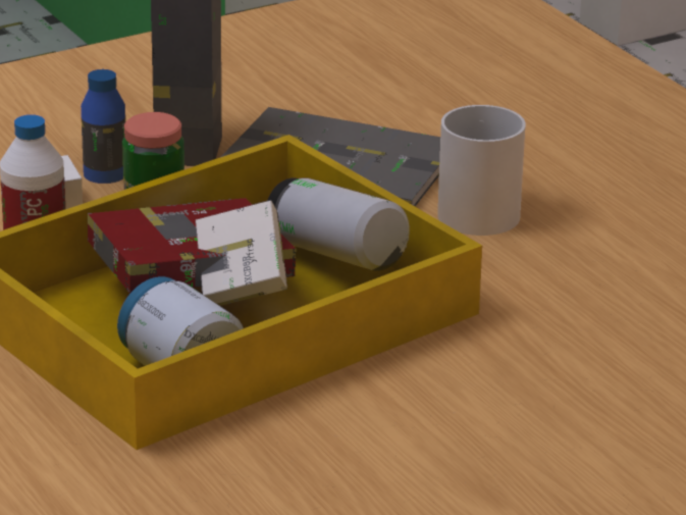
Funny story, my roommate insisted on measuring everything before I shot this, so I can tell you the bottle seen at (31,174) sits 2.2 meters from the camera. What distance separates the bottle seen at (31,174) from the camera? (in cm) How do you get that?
Distance = 220.0 cm (as stated)
There's nothing to calculate: the depth is 220.0 cm.
